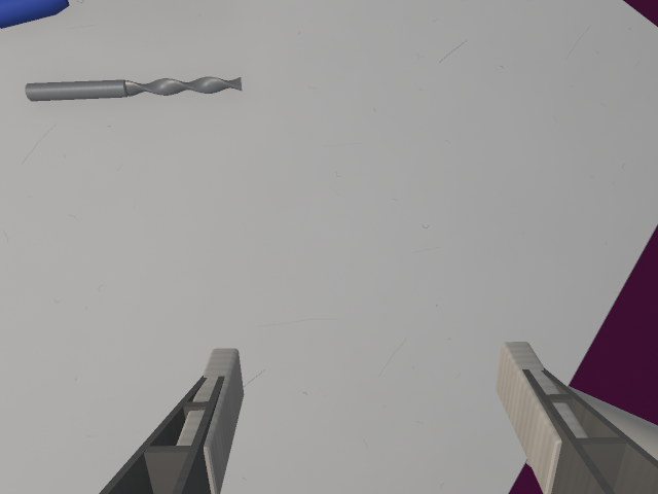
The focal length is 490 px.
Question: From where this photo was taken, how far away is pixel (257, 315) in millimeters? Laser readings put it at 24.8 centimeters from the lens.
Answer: 248 millimeters from the camera.

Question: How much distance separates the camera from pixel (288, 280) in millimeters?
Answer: It's 250 millimeters away.

